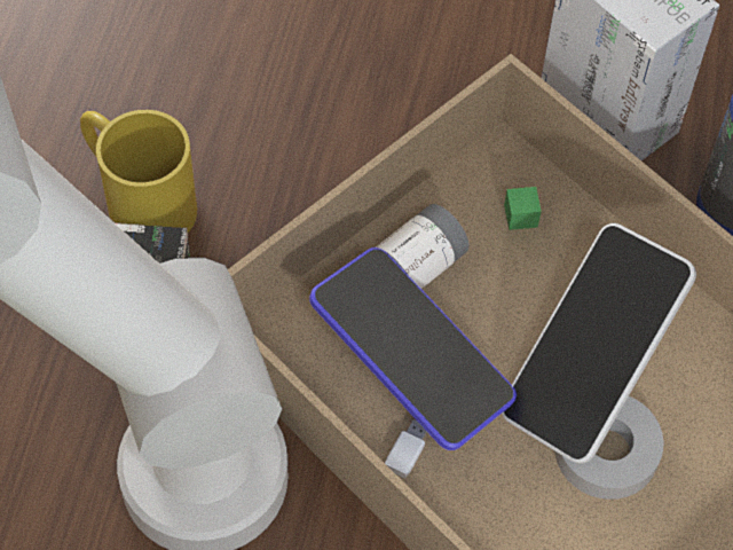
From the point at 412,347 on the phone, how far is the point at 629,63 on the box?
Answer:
25.2cm.
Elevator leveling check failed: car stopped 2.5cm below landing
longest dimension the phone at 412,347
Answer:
14.6cm.
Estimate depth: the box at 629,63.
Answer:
115.3cm.
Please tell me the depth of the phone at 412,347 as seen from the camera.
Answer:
111.5cm.
